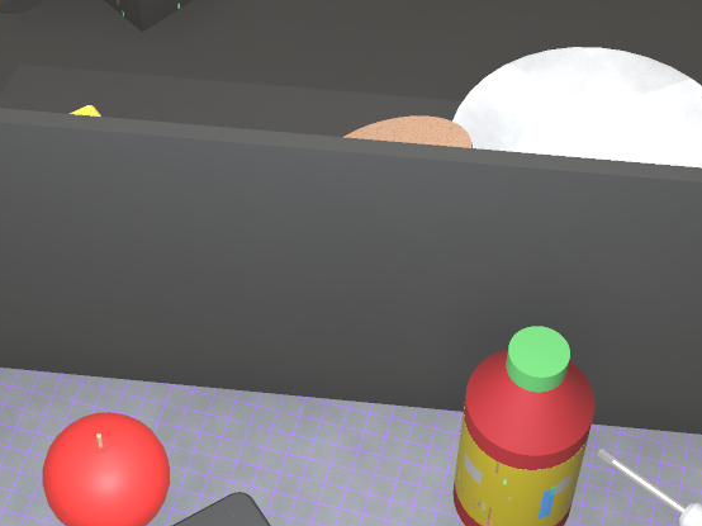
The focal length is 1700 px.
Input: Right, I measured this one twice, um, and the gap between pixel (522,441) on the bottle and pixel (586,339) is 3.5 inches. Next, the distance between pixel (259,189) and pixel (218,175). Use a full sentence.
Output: Between pixel (259,189) and pixel (218,175), the distance is 0.8 inches.
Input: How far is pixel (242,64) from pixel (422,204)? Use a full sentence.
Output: The direct distance between pixel (242,64) and pixel (422,204) works out to 13.3 inches.
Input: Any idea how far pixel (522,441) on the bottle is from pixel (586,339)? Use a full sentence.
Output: The straight-line distance between pixel (522,441) on the bottle and pixel (586,339) is 3.5 inches.
